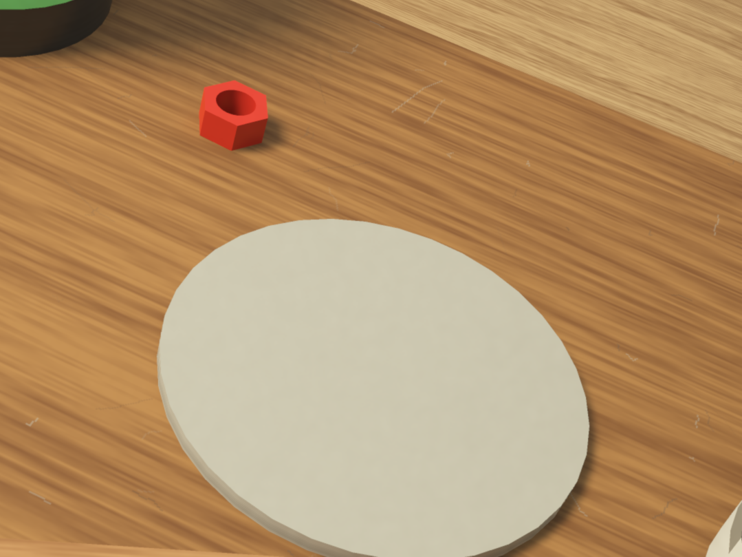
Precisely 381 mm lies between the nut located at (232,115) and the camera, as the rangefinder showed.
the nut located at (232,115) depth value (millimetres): 381
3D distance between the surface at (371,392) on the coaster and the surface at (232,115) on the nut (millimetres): 99
